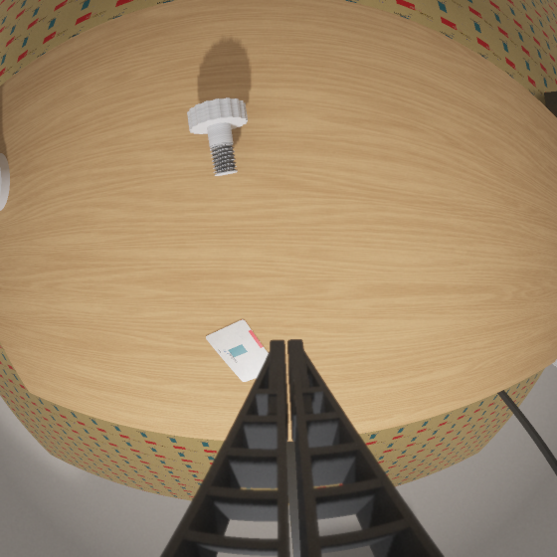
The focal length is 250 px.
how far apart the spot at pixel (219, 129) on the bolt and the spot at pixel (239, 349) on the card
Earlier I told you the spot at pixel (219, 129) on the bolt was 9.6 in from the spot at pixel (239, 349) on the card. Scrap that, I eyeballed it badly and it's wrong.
9.1 in
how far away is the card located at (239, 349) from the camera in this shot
11 in
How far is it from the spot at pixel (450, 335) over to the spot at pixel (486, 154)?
10.2 in
